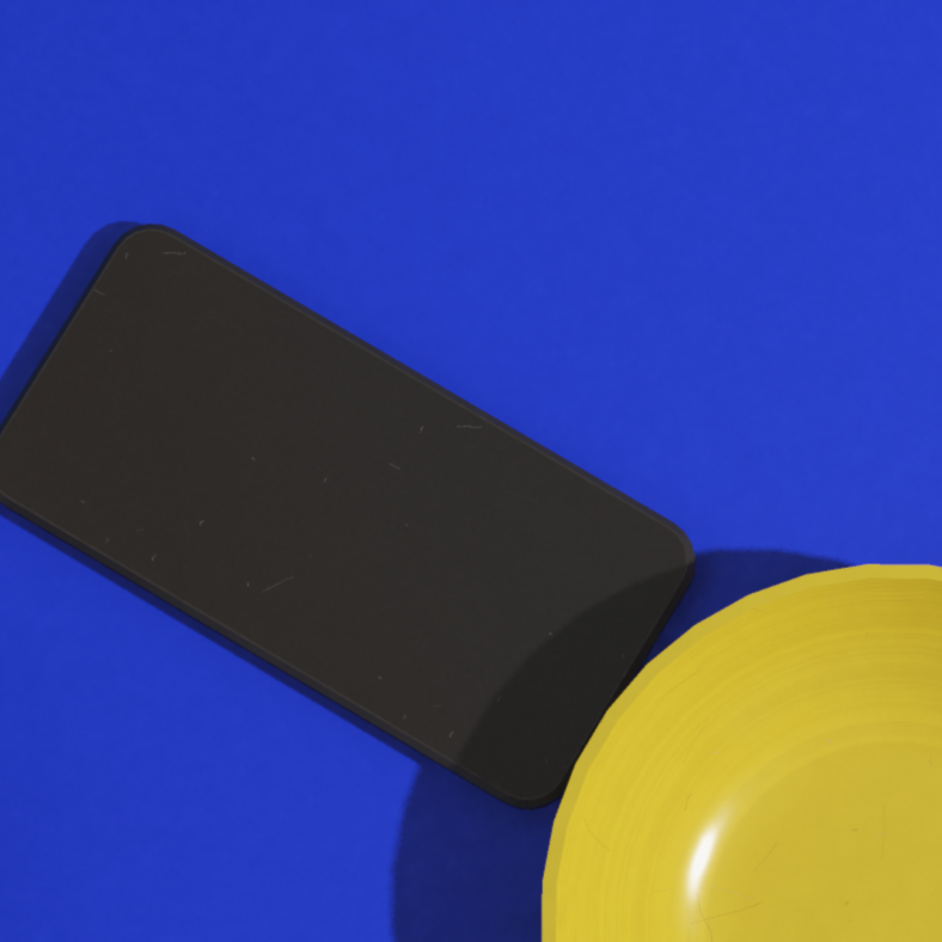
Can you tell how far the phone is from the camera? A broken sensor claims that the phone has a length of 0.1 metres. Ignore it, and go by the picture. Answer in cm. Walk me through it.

True span ≈ 14.9 cm
Edges: (51, 344), (627, 685)
Apparent span = sqrt((627 - 51)^2 + (685 - 344)^2) = 669 px
Focal length ≈ 6140 px
Distance from the camera = focal length * true span / apparent span = 6140 * 14.9 / 669 = 136.8 cm
